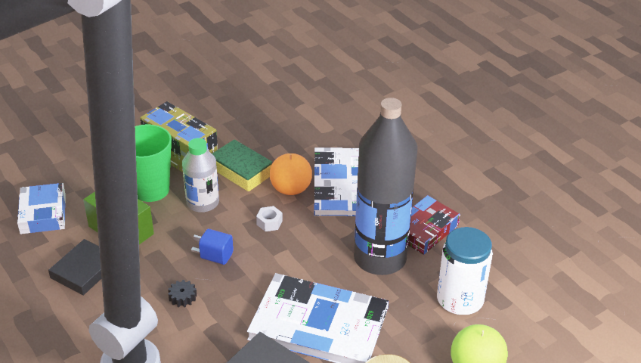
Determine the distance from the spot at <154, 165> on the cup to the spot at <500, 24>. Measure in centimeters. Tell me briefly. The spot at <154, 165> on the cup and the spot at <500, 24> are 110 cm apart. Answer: From what you told me, 110 cm.
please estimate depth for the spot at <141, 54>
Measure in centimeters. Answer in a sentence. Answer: That's 246.2 cm.
